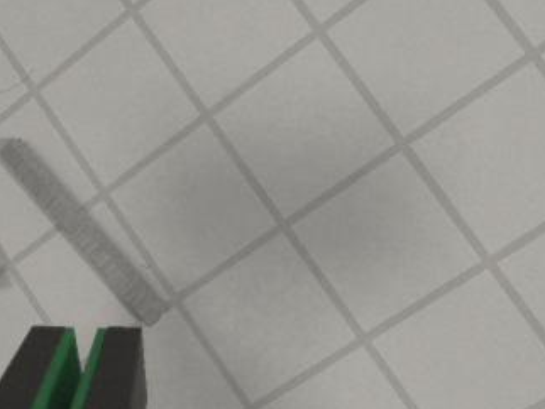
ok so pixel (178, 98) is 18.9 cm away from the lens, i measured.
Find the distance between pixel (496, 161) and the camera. 18.4 cm.
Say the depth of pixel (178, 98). 18.9 cm.
